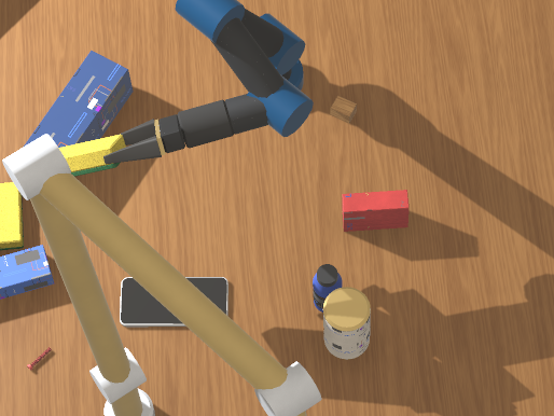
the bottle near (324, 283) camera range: 290 cm
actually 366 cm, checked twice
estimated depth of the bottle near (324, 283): 366 cm
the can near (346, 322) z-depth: 360 cm
